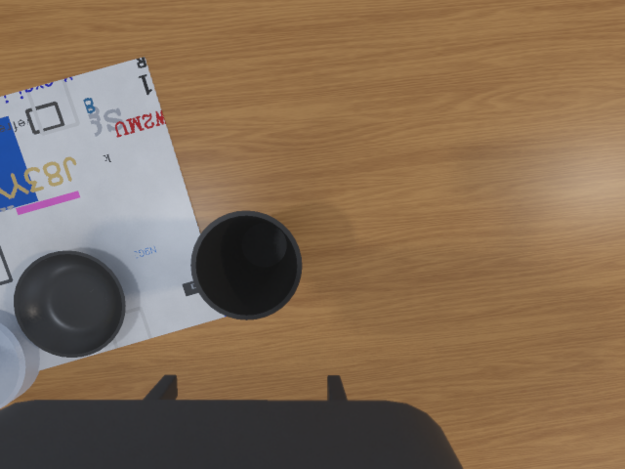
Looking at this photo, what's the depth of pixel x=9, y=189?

0.312 metres

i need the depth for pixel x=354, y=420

0.072 metres

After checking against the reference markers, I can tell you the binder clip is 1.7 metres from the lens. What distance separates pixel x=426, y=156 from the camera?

0.326 metres

